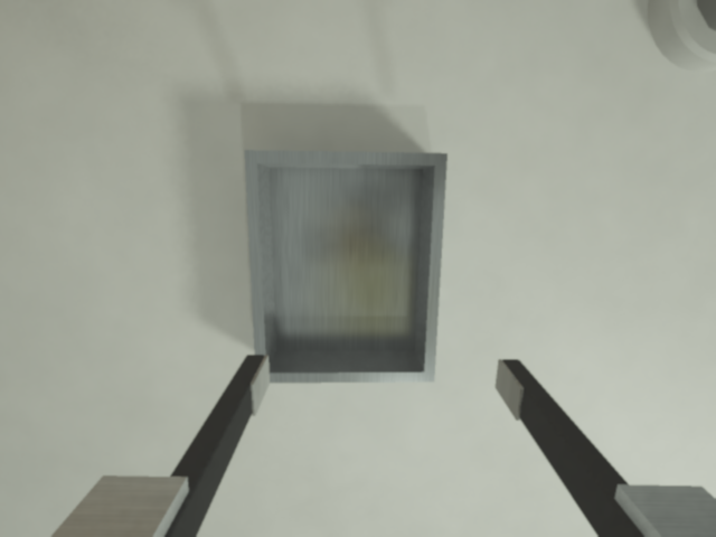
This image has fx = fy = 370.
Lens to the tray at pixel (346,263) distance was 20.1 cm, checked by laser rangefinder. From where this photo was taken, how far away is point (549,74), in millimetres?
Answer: 187 mm.
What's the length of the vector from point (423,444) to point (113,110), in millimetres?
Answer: 254 mm.
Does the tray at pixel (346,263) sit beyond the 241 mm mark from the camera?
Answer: No.
